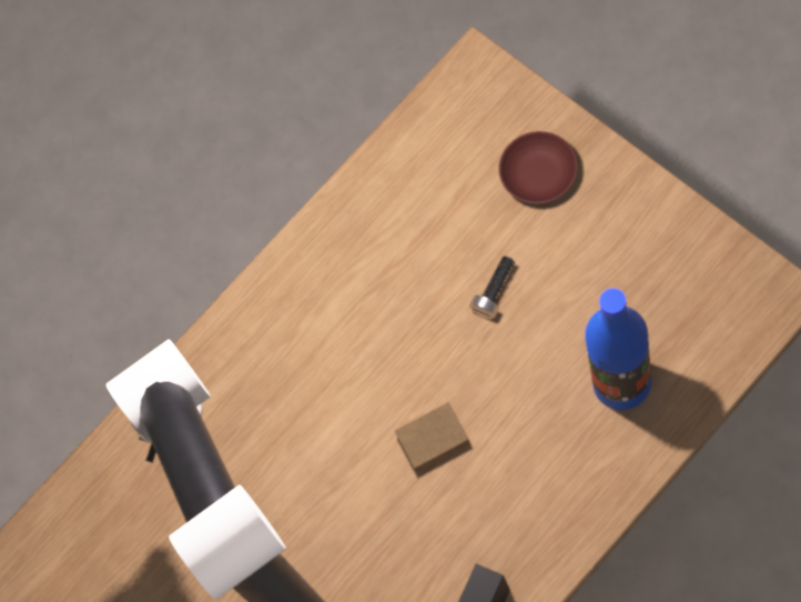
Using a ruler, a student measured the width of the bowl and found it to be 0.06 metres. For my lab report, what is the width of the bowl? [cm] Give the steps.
Physical span = 6.0 cm (from the question)
Answer: 6.0 cm
